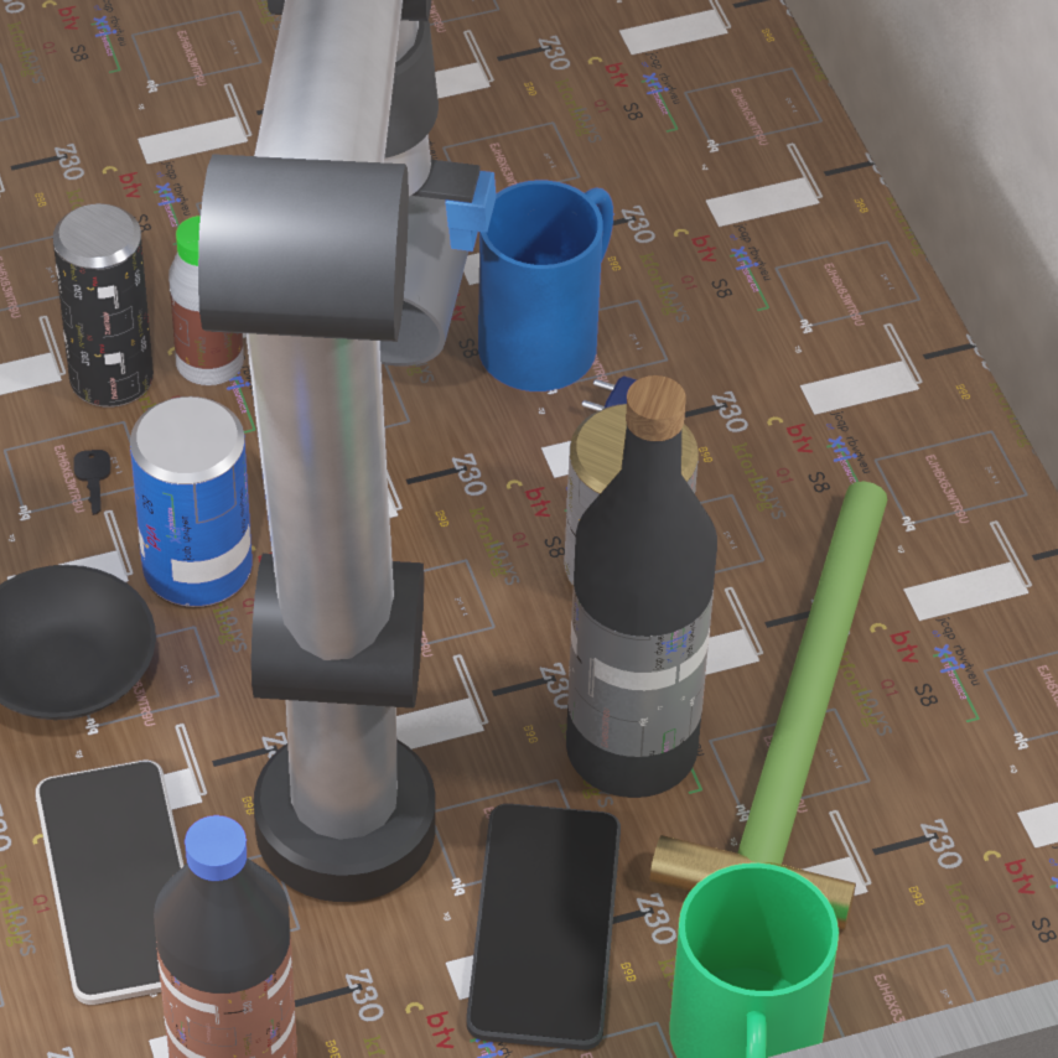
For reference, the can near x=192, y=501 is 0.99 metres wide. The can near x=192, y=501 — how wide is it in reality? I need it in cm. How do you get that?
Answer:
0.99 metres can't be right, so I'll go by the picture.
Depth ≈ 211.4 cm
Edge pixels: (136, 505), (246, 498)
Apparent span = √((246 − 136)² + (505 − 498)²) = 110 px
Focal length ≈ 3650 px
Real span = depth × apparent span ÷ focal length = 211.4 × 110 ÷ 3650 = 6.4 cm
